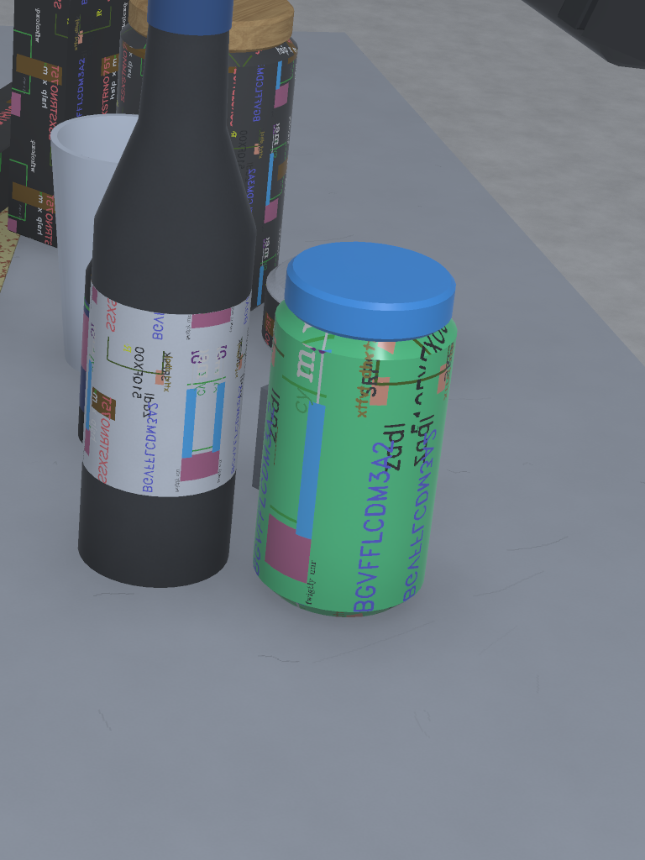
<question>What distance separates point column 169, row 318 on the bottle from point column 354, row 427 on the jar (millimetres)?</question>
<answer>78 mm</answer>
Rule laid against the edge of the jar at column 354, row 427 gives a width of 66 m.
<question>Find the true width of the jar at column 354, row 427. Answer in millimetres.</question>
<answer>Roughly 66 mm. The 66 m figure must have the wrong number or unit.</answer>
